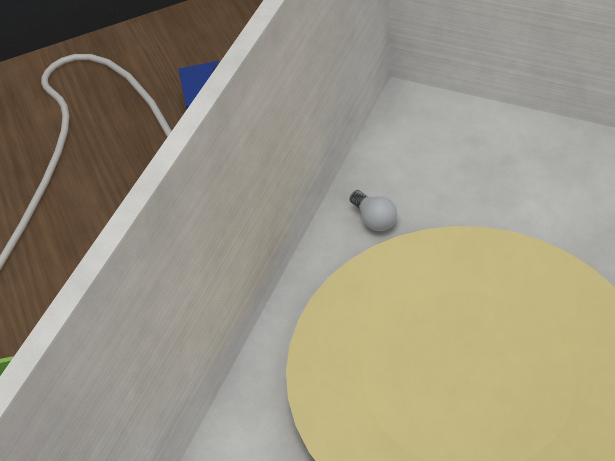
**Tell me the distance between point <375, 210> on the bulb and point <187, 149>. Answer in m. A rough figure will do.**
0.24 m.

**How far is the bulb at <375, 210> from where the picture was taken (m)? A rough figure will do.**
0.79 m.

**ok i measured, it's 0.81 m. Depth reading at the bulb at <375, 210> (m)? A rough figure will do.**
0.81 m.

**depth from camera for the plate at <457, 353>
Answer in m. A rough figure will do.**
0.75 m.

